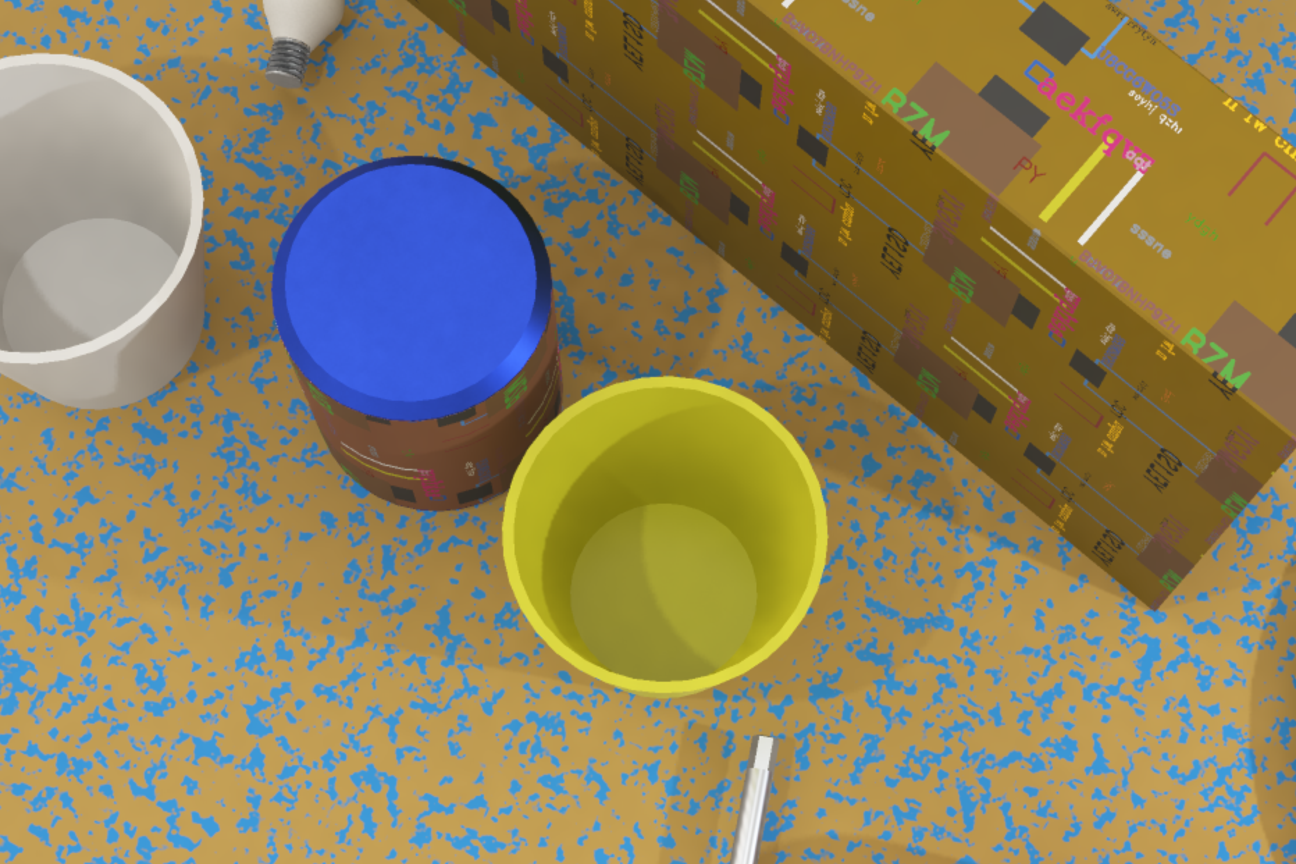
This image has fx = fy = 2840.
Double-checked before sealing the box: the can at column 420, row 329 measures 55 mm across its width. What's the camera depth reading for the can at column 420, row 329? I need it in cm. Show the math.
True span = 5.5 cm (your figure)
Opposite edges: (286, 348), (555, 318)
Span in the image = √((555 − 286)² + (348 − 318)²) = 271 px
Depth = focal length × true span ÷ span in the image = 2840 × 5.5 ÷ 271 = 57.6 cm
